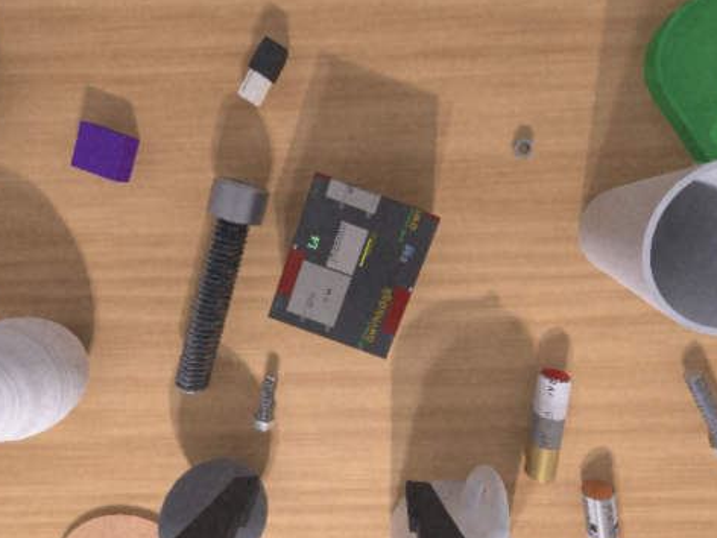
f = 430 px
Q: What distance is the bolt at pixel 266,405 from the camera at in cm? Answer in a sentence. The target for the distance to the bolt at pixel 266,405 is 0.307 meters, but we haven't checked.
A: The z-distance from the camera to the bolt at pixel 266,405 is 26.6cm.
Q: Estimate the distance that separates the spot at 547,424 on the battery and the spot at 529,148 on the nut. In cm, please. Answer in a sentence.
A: The spot at 547,424 on the battery and the spot at 529,148 on the nut are 15.9cm apart.
